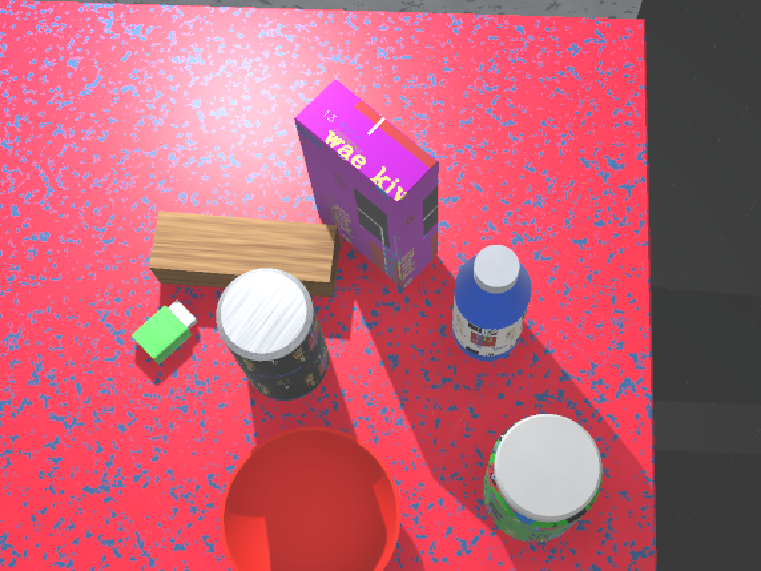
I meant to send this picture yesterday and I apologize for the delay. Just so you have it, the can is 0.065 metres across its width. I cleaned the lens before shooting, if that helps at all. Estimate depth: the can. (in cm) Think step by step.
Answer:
True span ≈ 6.5 cm (given)
Opposite edges: (233, 355), (316, 313)
Span in pixels = √((316 − 233)² + (355 − 313)²) = 93 px
Focal length ≈ 1060 px
Distance from the camera = focal length × true span ÷ span in pixels = 1060 × 6.5 ÷ 93 = 74.1 cm
